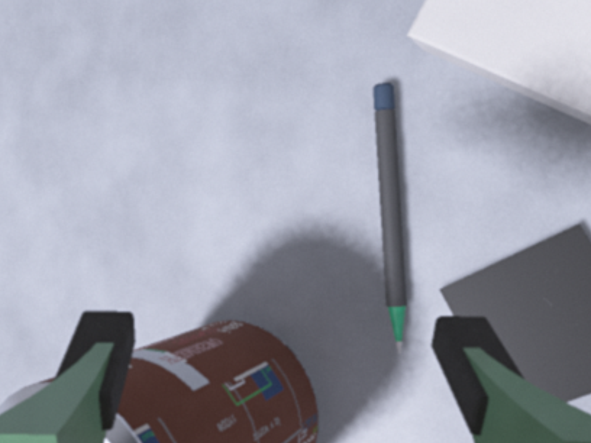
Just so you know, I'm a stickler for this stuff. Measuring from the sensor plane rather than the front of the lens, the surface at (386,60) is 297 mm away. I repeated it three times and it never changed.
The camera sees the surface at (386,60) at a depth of 297 mm.
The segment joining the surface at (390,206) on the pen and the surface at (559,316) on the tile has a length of 83 mm.
